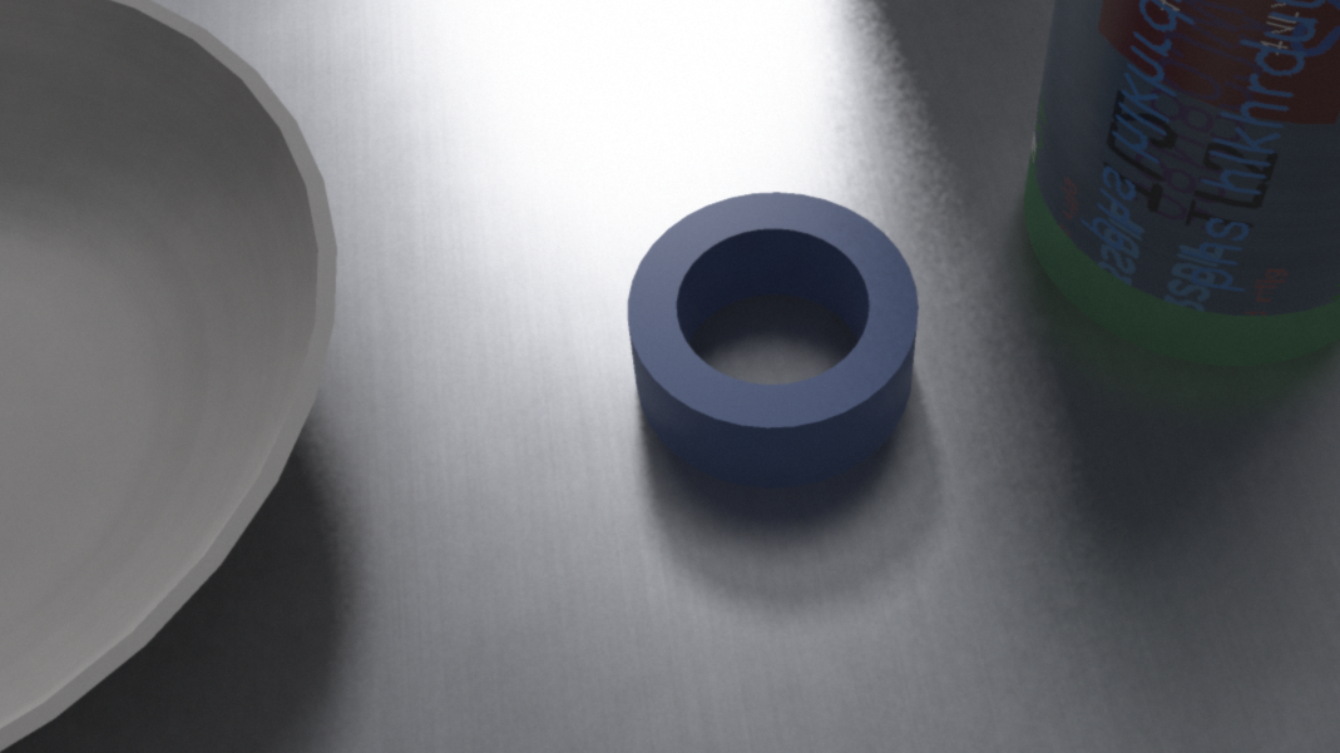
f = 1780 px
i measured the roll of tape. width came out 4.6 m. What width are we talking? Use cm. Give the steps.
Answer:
4.6 m can't be right, so I'll go by the picture.
Depth ≈ 29.1 cm
Opposite edges: (631, 340), (915, 340)
Size in pixels = 915 − 631 = 284 px
True size = depth × size in pixels / focal length = 29.1 × 284 / 1780 = 4.6 cm
